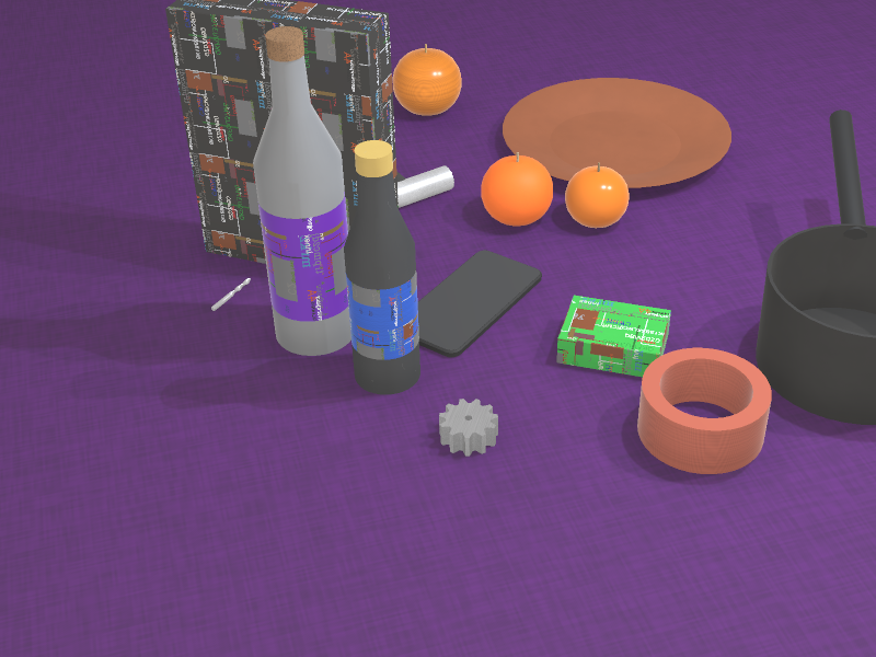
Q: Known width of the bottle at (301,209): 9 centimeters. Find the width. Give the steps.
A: Real size ≈ 9.0 cm (your figure)
Answer: 9.0 cm
